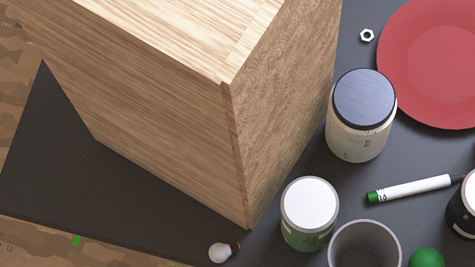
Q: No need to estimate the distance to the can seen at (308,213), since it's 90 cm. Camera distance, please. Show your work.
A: Distance from the camera = 90.0 cm (your figure)
No estimate is needed, so the answer is 90.0 cm.
